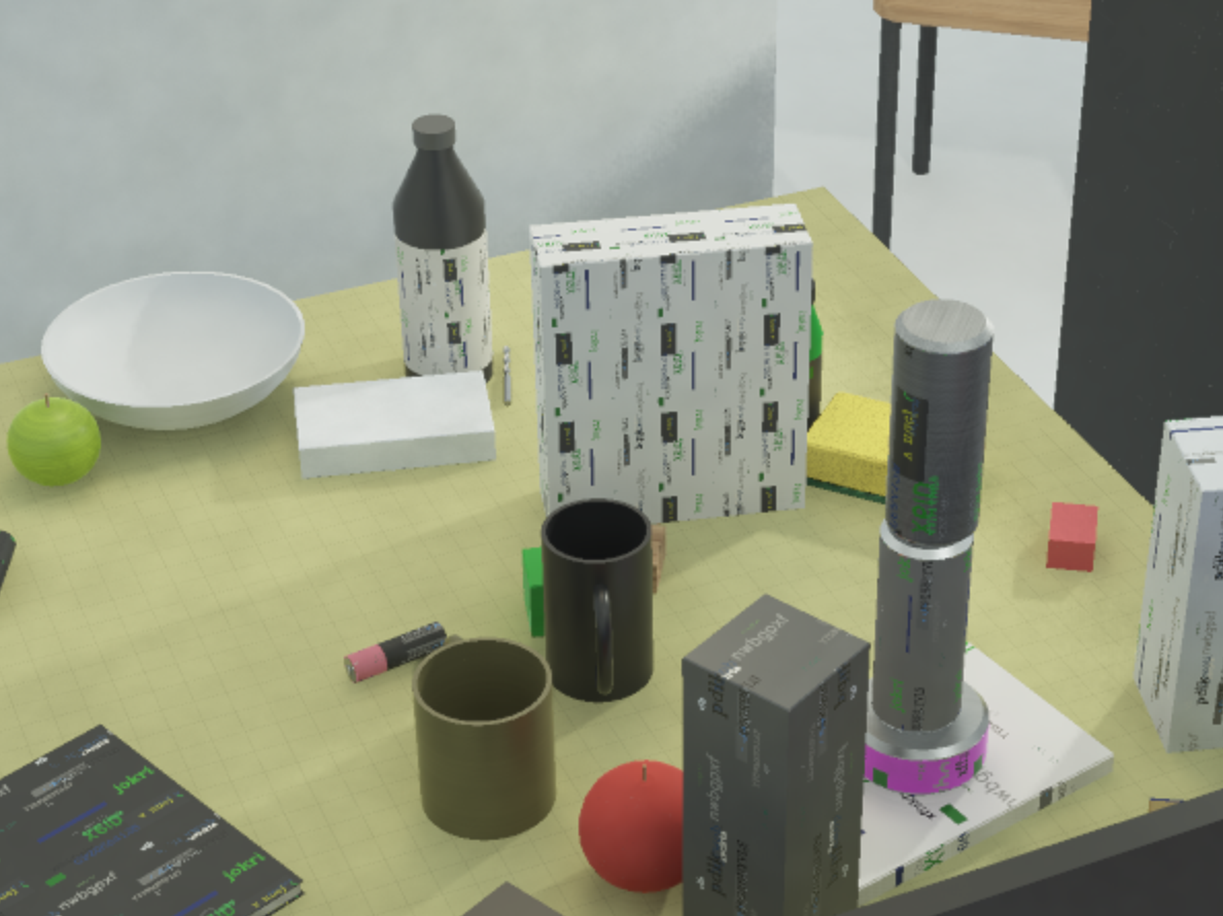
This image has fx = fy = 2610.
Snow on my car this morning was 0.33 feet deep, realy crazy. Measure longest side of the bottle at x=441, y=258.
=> 0.6 feet
